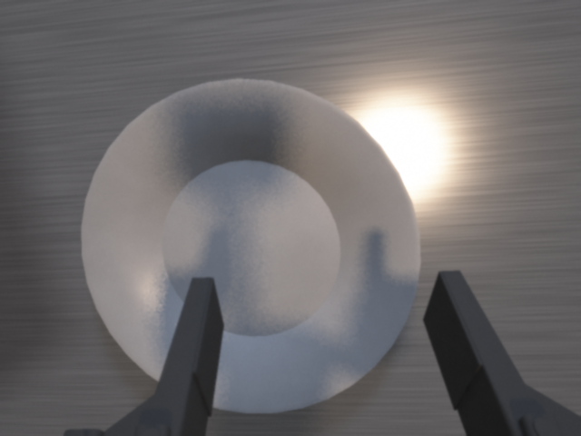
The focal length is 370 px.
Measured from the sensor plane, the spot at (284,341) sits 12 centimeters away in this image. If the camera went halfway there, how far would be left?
6 centimeters
